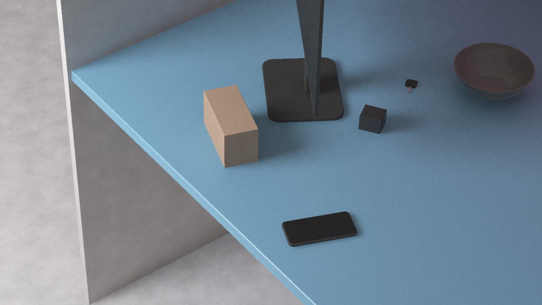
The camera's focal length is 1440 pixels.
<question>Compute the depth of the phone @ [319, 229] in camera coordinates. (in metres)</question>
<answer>2.92m</answer>
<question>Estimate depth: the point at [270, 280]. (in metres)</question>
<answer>3.9m</answer>
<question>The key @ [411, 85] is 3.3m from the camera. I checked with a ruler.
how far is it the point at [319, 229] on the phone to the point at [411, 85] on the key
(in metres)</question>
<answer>0.53m</answer>
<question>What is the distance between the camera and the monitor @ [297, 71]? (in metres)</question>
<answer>3.32m</answer>
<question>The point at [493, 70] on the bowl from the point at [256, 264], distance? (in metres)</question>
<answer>0.98m</answer>
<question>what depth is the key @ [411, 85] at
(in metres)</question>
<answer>3.3m</answer>
